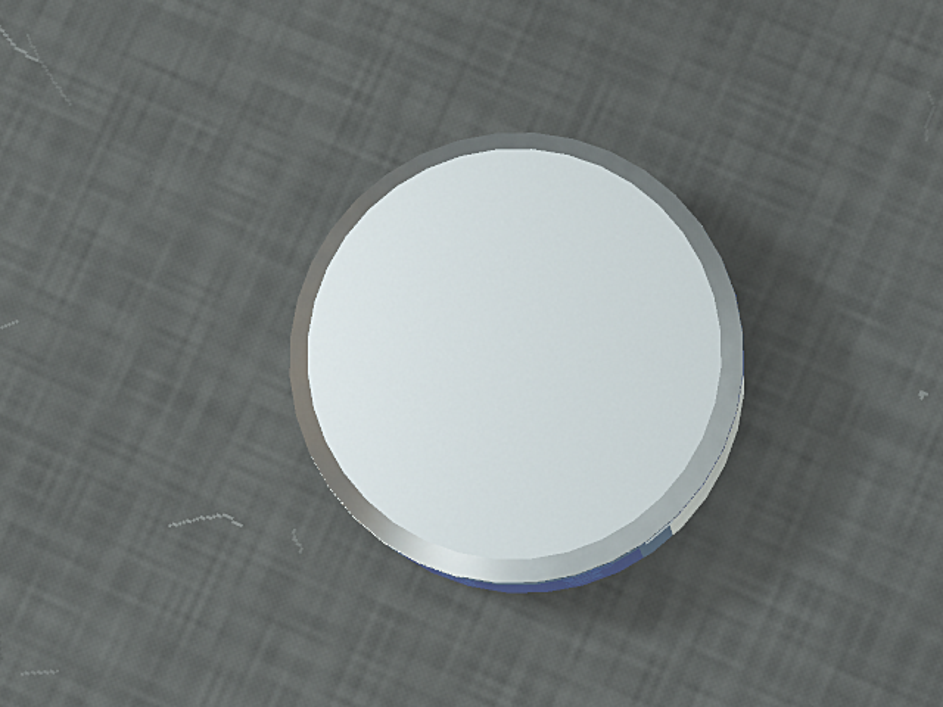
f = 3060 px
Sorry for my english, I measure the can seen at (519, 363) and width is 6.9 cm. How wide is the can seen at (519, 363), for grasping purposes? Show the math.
Physical span ≈ 6.9 cm (your figure)
There's nothing to calculate: the width is 6.9 cm.
